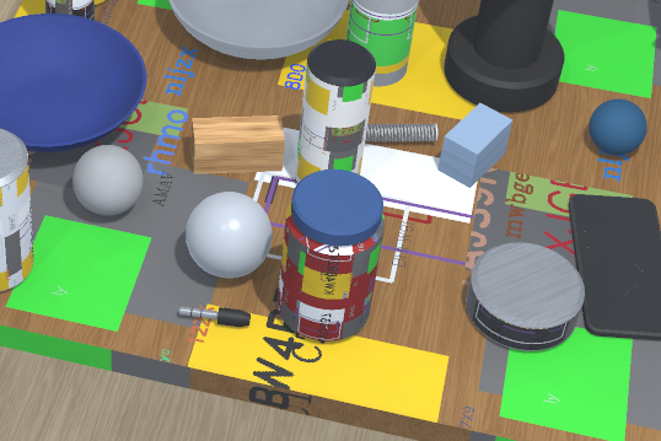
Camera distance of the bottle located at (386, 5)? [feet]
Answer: 4.5 ft
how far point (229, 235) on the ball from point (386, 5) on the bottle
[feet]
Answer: 0.9 ft
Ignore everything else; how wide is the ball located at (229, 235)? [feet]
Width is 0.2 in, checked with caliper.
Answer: That 0.2 in doesn't fit this picture. I'd estimate 0.2 ft.
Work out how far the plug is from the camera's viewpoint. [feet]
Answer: 4.1 ft
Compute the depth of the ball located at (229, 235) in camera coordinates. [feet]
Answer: 4 ft
